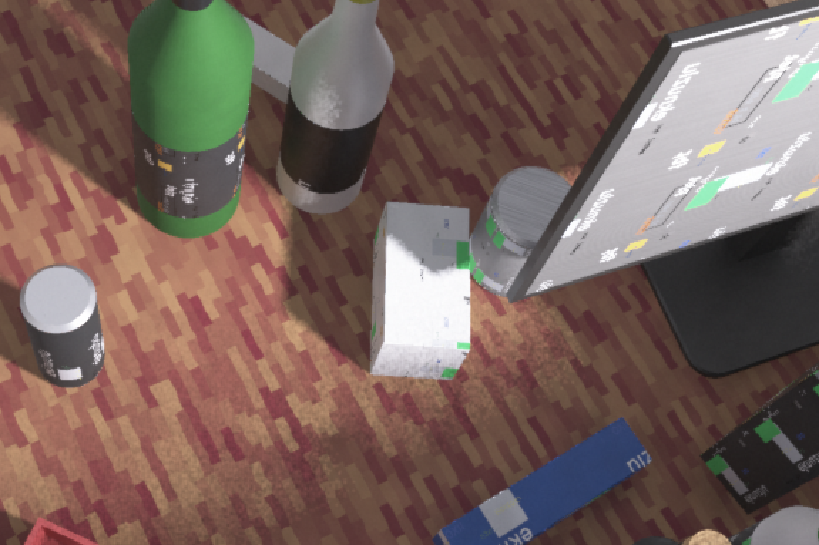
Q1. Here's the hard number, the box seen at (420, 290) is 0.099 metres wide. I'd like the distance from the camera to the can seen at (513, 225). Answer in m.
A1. 1.257 metres.

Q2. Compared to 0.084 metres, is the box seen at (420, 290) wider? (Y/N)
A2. Y

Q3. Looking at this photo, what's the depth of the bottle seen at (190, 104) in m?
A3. The camera is 1.103 metres from the bottle seen at (190, 104).

